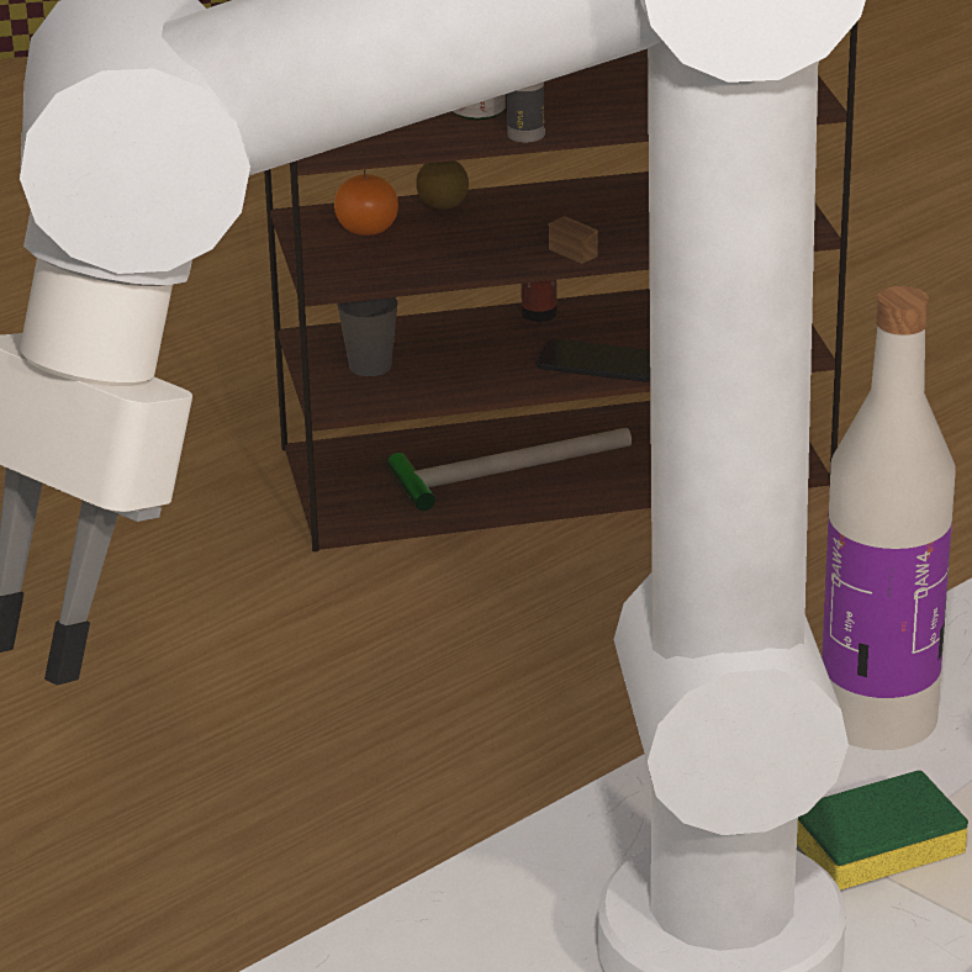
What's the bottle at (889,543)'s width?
0.07 metres.
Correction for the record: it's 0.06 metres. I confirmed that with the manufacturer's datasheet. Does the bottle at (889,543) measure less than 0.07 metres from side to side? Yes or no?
Yes.
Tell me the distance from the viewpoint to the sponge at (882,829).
1.4 metres.
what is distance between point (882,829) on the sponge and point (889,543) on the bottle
0.14 metres.
